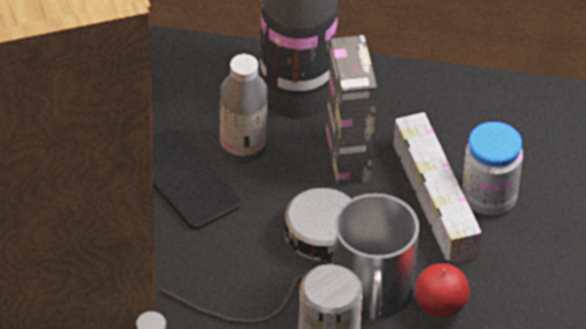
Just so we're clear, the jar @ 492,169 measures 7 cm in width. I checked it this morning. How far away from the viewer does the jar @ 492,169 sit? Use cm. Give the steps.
True size = 7.0 cm (as stated)
Edge pixels: (464, 166), (519, 171)
Apparent size = sqrt((519 - 464)**2 + (171 - 166)**2) = 55 px
Focal length ~ 2920 px
Depth = focal length * true size / apparent size = 2920 * 7.0 / 55 = 371.6 cm
